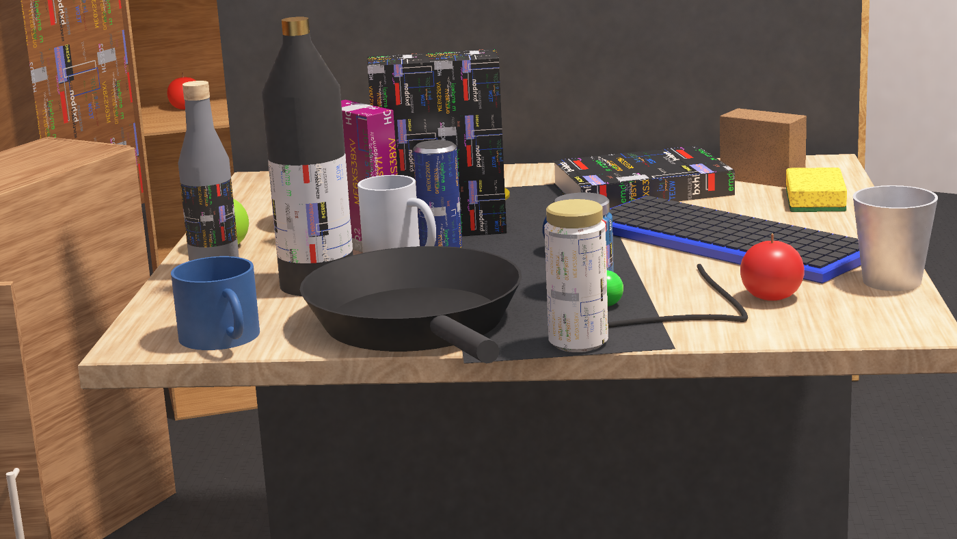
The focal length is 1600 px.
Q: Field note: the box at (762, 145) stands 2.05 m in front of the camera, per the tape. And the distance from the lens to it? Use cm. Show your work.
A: Depth = 205.0 cm (as stated)
Answer: 205.0 cm
